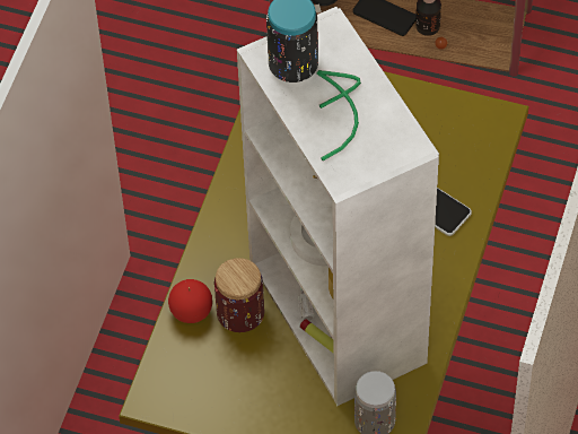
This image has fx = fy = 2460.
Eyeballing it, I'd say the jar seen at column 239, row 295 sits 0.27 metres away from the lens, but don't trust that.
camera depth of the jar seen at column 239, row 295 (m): 4.17
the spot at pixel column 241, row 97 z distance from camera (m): 3.92
